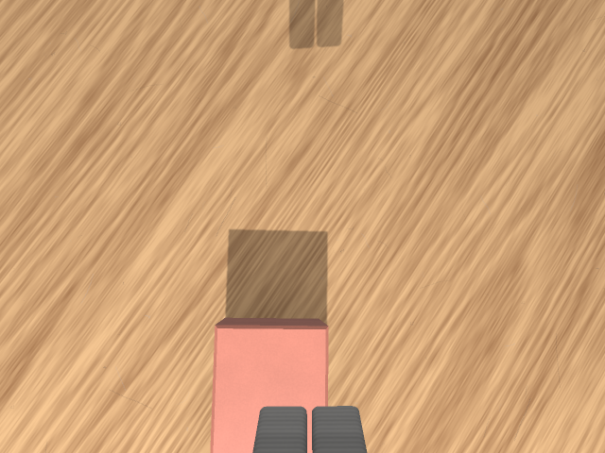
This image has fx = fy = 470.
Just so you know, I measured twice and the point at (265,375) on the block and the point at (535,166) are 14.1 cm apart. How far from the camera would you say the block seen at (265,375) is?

14.9 cm

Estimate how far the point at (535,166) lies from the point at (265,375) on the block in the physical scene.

14.1 cm

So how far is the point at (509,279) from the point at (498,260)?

0.9 cm

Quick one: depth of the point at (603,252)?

19.7 cm

